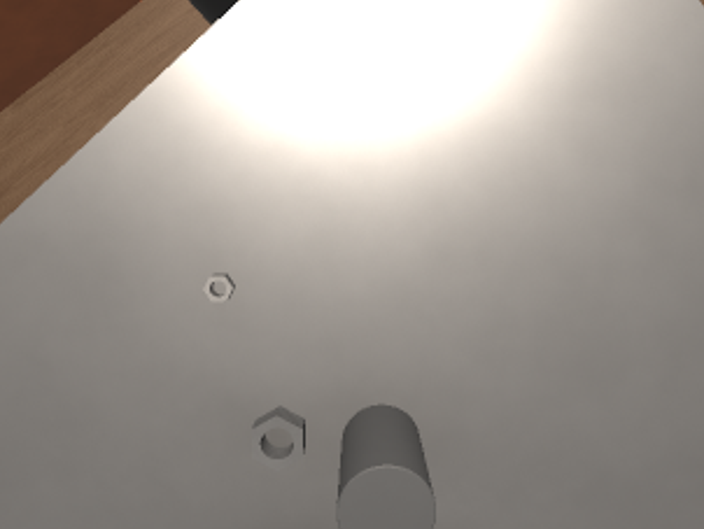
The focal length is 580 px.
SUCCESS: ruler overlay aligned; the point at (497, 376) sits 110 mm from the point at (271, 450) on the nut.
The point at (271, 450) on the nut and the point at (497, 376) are 110 mm apart.
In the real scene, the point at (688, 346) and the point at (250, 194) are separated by 214 mm, point to point.
